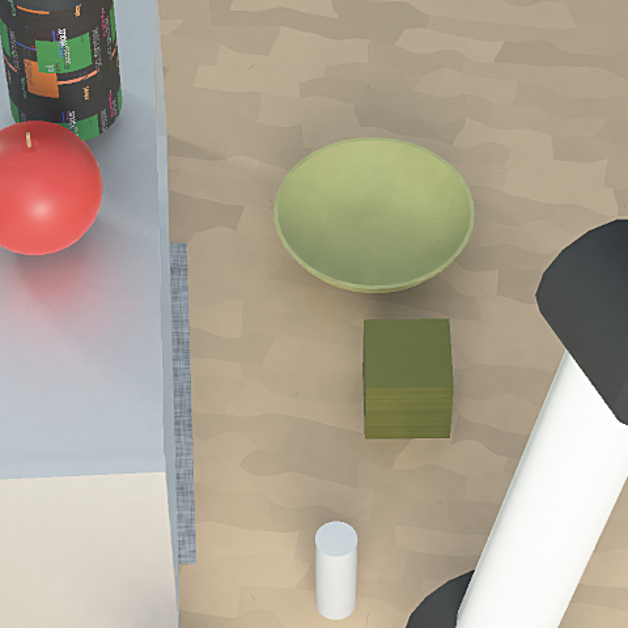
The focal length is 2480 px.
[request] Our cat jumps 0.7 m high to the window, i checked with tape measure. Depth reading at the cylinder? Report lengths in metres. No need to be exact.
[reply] 1.5 m.
